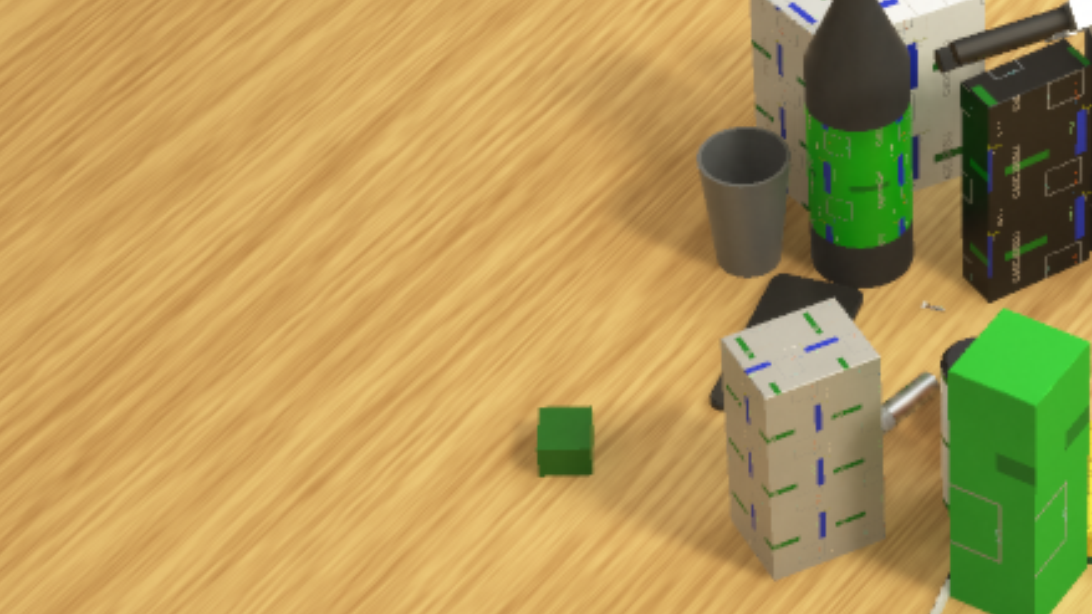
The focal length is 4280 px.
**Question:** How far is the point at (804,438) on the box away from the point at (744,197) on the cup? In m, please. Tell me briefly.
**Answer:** I get 0.3 m.

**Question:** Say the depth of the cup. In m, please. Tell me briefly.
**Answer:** Looks like 3.09 m.

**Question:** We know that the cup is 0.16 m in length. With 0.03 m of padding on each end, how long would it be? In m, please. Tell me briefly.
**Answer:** That would be 0.22 m.

